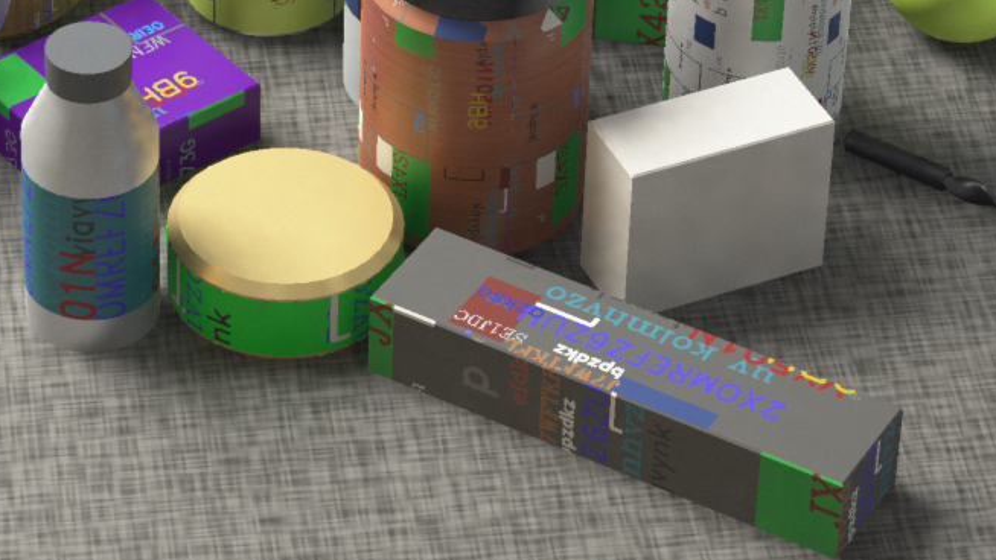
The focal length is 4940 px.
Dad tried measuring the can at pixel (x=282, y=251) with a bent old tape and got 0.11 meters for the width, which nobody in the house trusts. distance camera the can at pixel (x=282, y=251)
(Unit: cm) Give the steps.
Physical size ~ 8.4 cm
Edges: (166, 253), (402, 253)
Size in the image = 402 - 166 = 236 px
Depth = focal length * physical size / size in the image = 4940 * 8.4 / 236 = 175.8 cm
